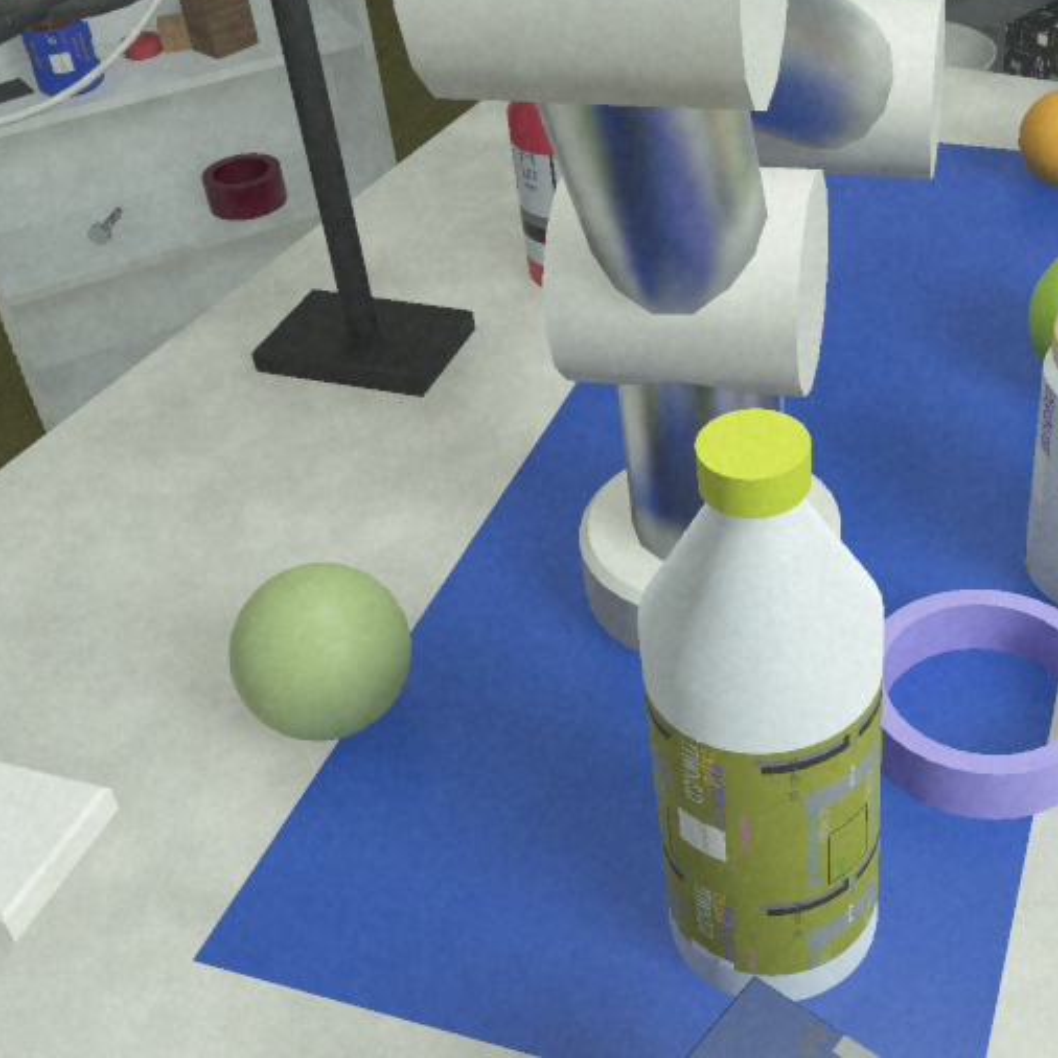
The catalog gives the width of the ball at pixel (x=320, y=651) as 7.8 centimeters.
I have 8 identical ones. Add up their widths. 62.4 centimeters
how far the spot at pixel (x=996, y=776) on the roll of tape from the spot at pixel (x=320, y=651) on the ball 29.2 centimeters
